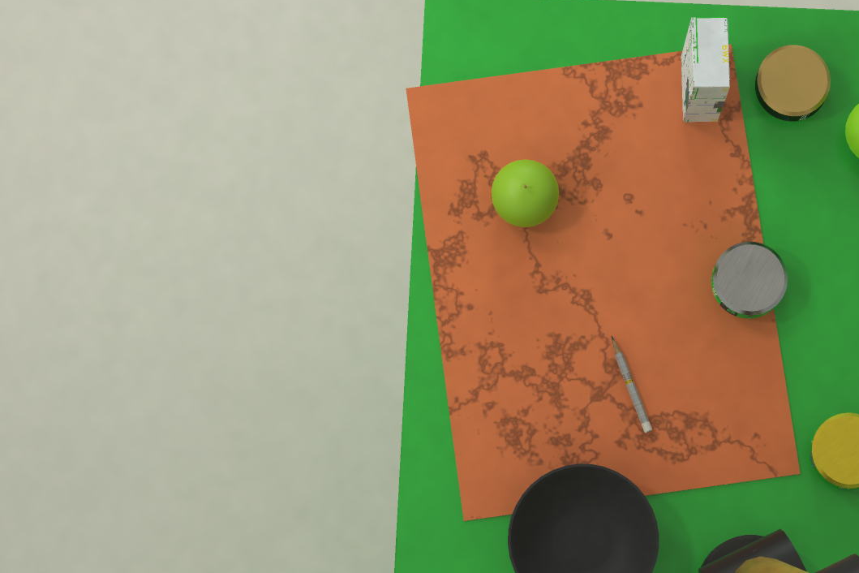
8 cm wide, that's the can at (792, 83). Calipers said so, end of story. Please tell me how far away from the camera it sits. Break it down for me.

True size = 8.0 cm (given)
Endpoints: (760, 67), (825, 99)
Size in pixels = √((825 − 760)² + (99 − 67)²) = 72 px
Focal length ≈ 2350 px
Depth = focal length × true size ÷ size in pixels = 2350 × 8.0 ÷ 72 = 261.1 cm
